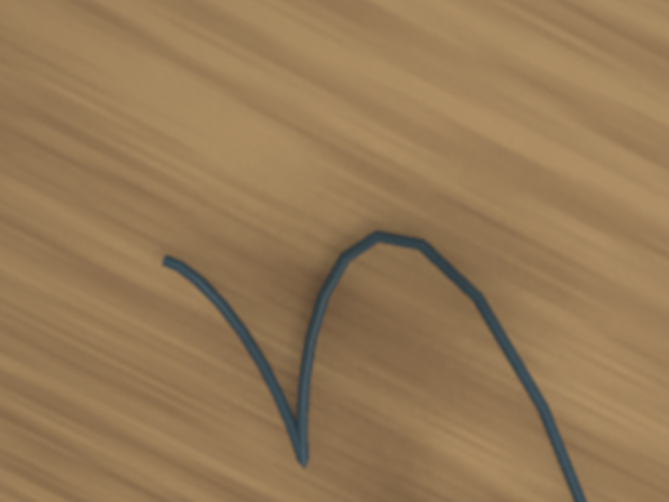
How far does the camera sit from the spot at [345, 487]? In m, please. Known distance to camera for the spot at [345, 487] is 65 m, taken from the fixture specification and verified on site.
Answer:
I think there's been a mix-up: it looks like 0.227 m, not 65 m.
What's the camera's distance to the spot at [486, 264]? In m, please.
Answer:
Around 0.207 m
